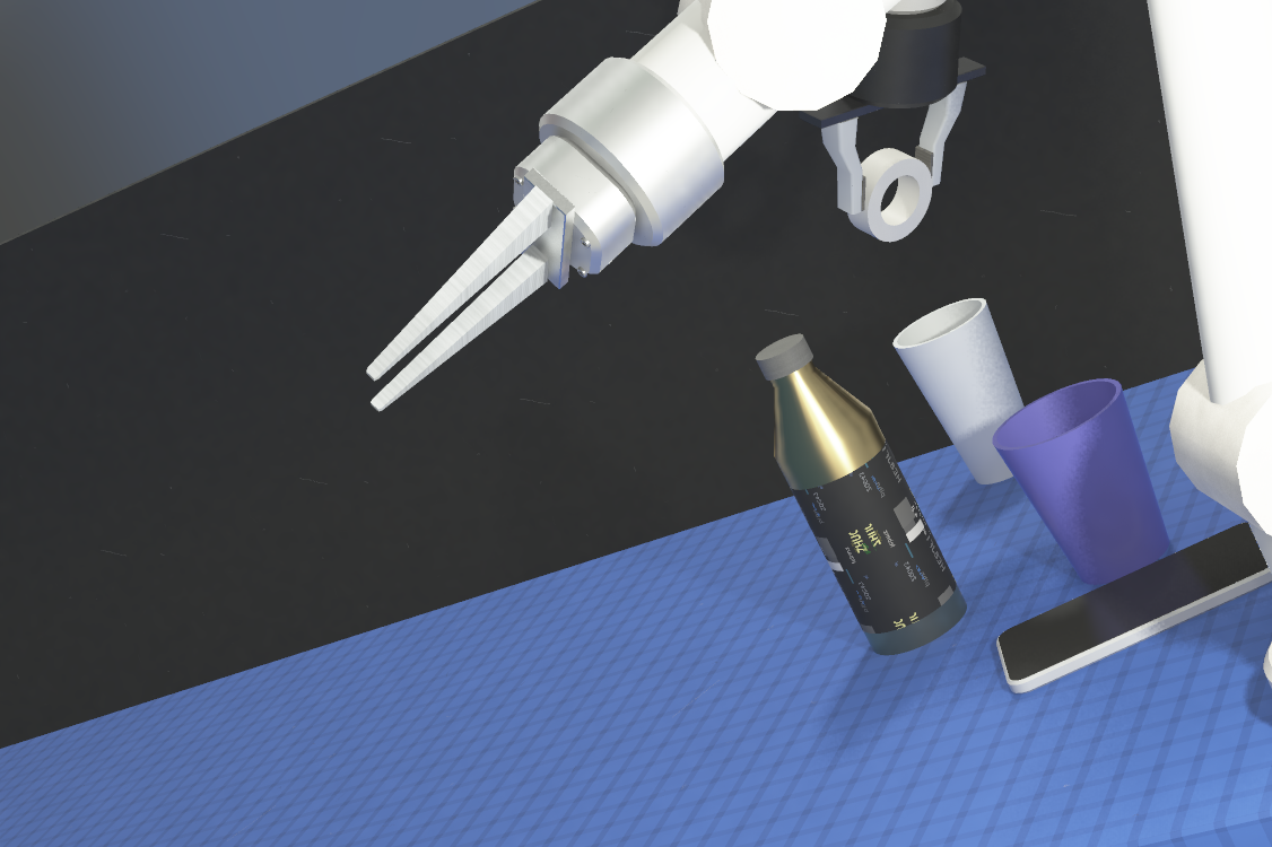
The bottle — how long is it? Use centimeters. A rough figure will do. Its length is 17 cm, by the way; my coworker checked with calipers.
17 cm

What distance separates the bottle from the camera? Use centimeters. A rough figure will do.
122 cm

